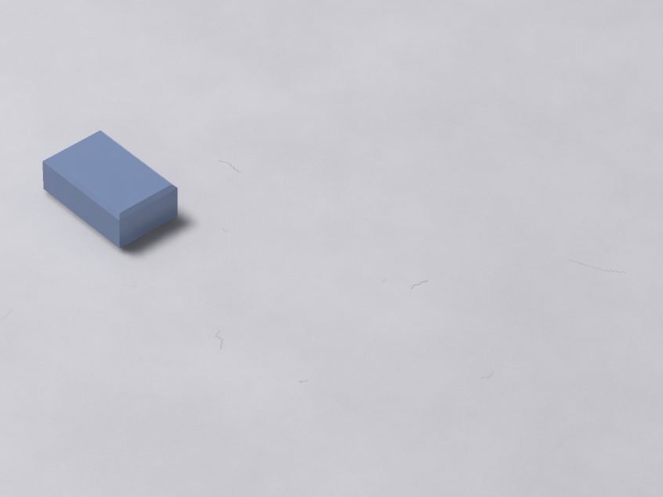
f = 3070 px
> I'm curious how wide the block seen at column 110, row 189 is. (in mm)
roughly 28 mm
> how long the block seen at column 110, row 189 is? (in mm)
close to 43 mm
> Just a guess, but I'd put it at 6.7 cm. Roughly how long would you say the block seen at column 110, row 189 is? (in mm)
I'd put the block seen at column 110, row 189 at 43 mm.
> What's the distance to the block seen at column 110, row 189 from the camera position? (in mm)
1034 mm, roughly.
